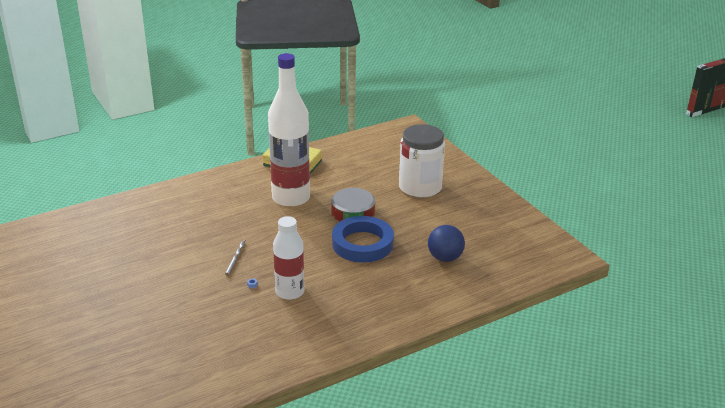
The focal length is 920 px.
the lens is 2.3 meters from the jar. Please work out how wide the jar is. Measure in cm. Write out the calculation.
Depth ≈ 230.0 cm (given)
Edge pixels: (399, 159), (444, 162)
Size in pixels = √((444 − 399)² + (162 − 159)²) = 45 px
Actual size = depth × size in pixels / focal length = 230.0 × 45 / 920 = 11.2 cm
